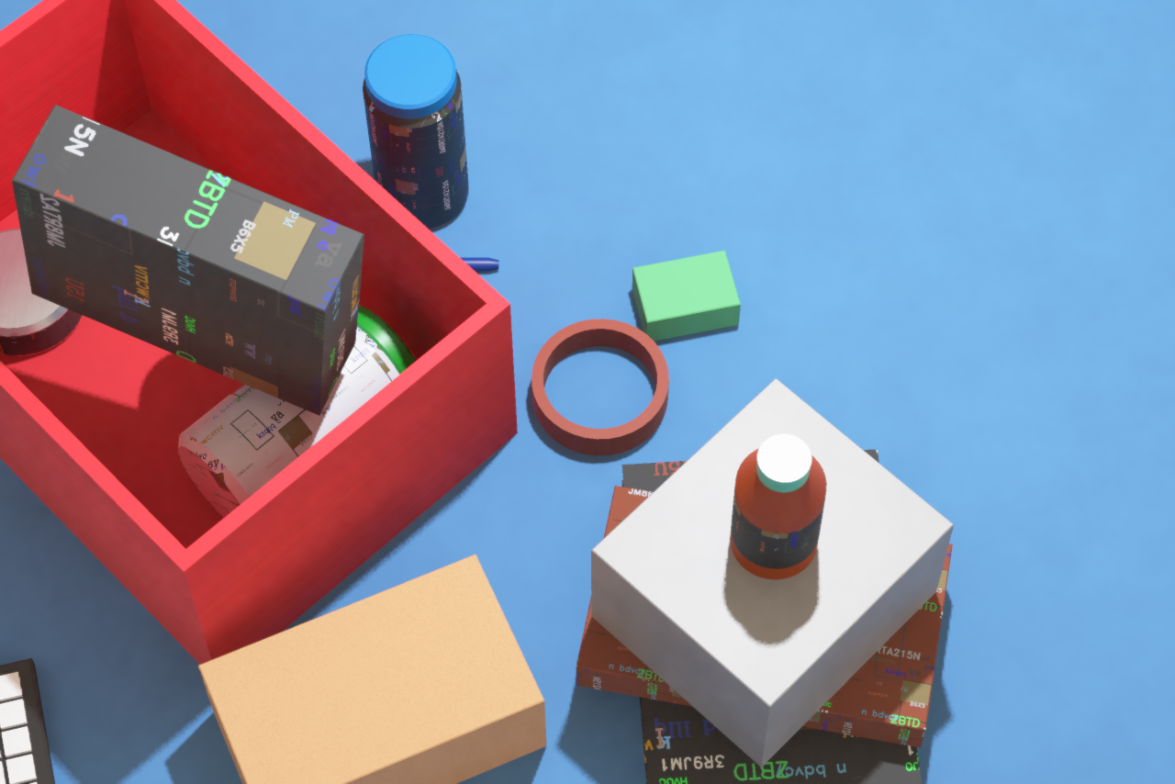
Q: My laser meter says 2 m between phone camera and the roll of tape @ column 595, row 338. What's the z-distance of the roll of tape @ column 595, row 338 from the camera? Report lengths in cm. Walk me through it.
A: Depth = 200.0 cm (given)
There's nothing to calculate: the depth is 200.0 cm.
